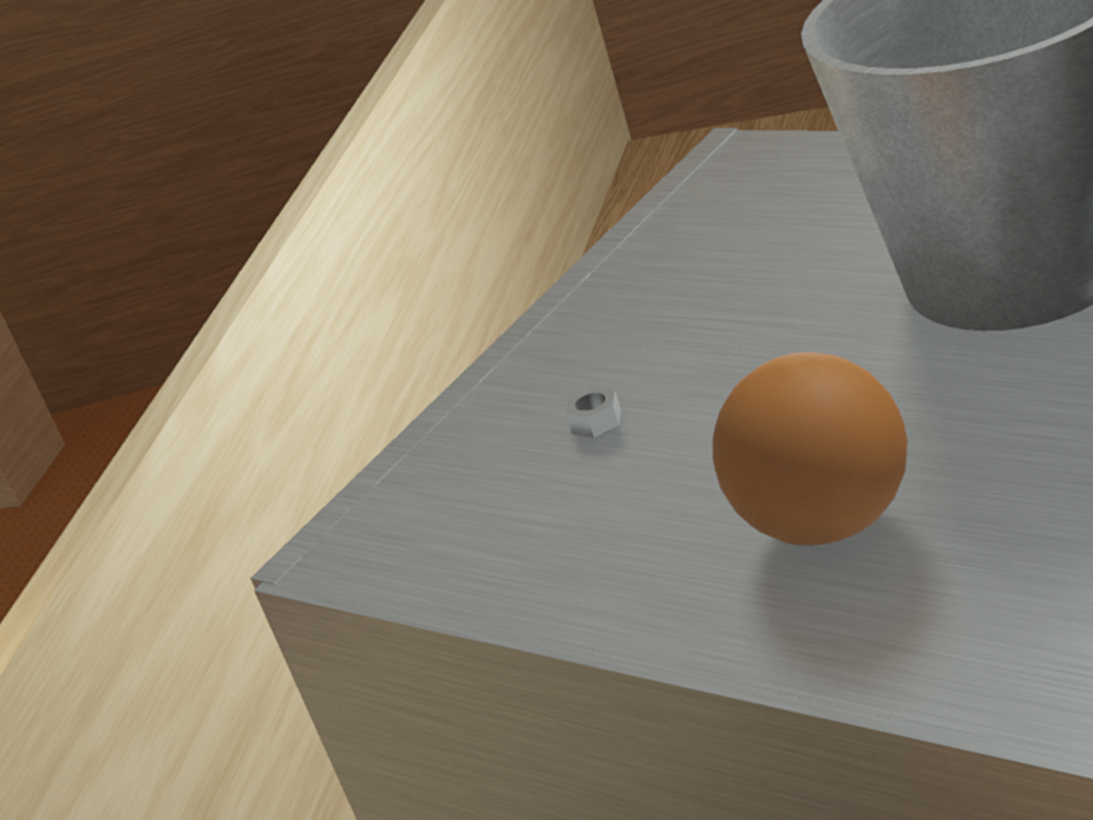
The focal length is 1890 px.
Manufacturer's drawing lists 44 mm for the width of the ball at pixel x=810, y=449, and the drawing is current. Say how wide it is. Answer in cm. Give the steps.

Real size ≈ 4.4 cm (from the question)
No estimate is needed, so the answer is 4.4 cm.
